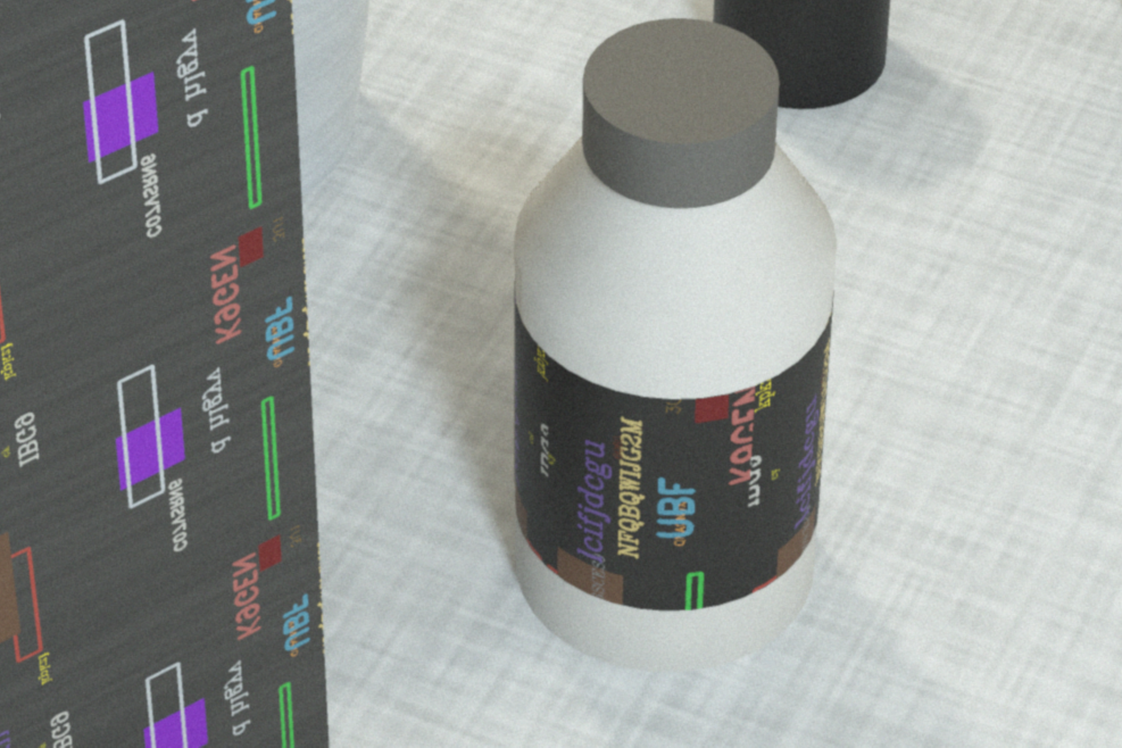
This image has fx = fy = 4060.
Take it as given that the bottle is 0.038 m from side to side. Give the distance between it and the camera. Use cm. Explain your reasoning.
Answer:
Actual size = 3.8 cm (given)
Opposite edges: (514, 341), (829, 348)
Size in the image = √((829 − 514)² + (348 − 341)²) = 315 px
Distance = focal length × actual size ÷ size in the image = 4060 × 3.8 ÷ 315 = 49.0 cm
